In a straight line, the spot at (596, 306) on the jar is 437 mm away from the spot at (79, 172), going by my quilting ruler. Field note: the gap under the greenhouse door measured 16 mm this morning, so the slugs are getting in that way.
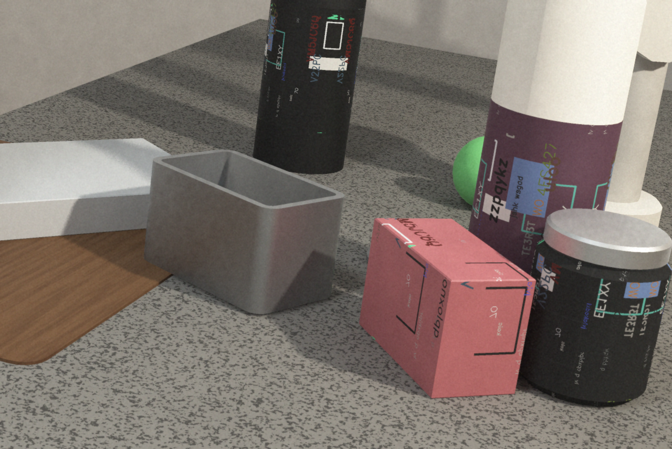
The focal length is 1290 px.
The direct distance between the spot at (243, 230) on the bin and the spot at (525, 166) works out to 188 mm.
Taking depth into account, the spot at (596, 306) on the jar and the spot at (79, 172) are 437 mm apart.
